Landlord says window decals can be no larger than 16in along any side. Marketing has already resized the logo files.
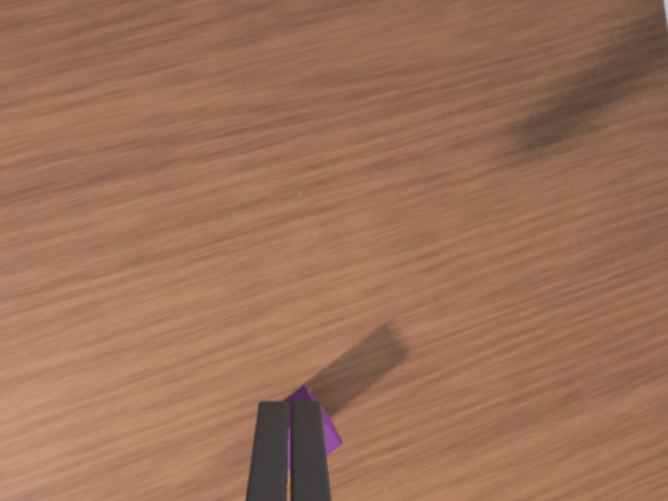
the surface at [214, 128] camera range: 9in
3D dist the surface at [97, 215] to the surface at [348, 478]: 8in
